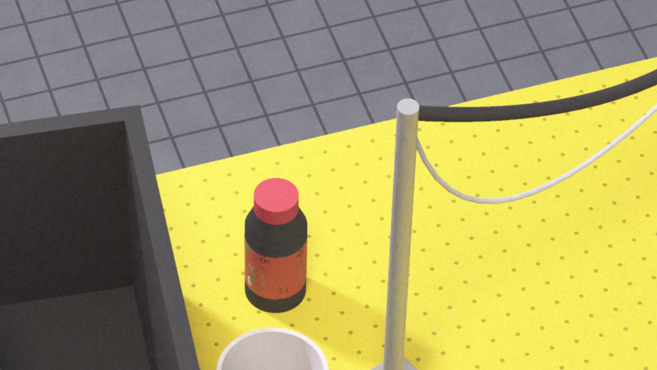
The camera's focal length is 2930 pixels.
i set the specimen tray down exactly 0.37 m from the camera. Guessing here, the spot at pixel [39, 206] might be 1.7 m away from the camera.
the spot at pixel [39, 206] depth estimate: 1.93 m.
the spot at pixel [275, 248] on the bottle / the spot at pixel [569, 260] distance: 0.22 m.
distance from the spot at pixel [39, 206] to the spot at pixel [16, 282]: 0.08 m.
